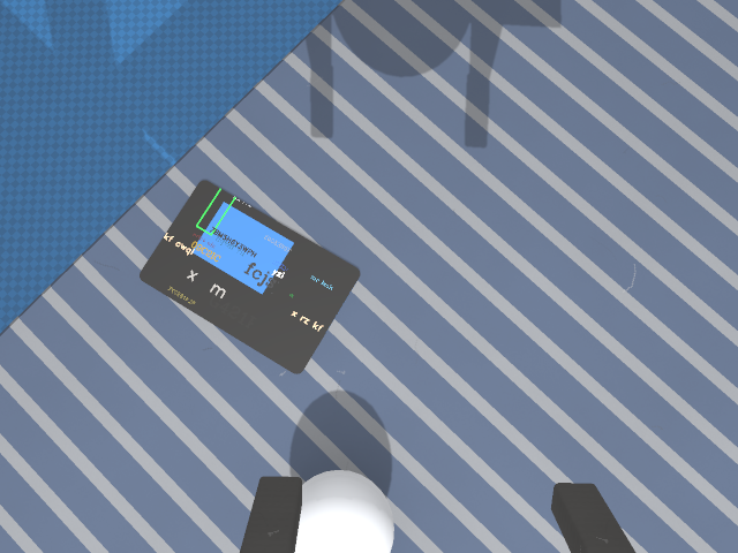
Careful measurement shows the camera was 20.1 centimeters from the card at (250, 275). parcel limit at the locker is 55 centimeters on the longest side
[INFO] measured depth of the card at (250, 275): 20.1 centimeters
